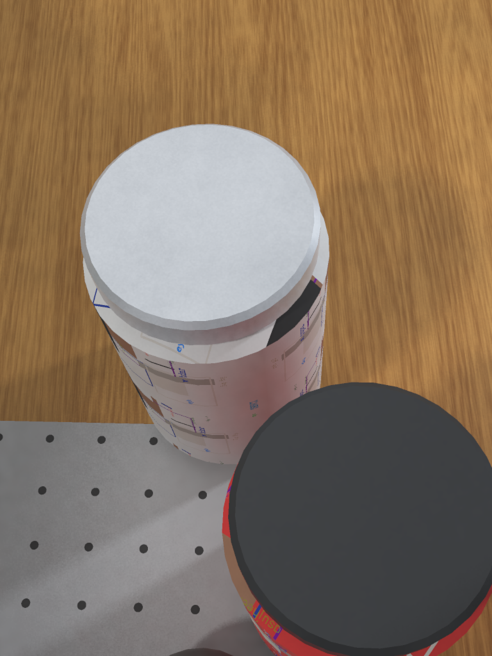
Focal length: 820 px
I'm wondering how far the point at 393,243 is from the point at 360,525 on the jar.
Roughly 22.7 centimeters in a straight line.
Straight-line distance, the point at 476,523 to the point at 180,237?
It comes to 12 centimeters.
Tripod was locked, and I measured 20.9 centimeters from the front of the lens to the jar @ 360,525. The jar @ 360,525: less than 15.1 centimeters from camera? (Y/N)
N.
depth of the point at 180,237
25.1 centimeters from the camera.
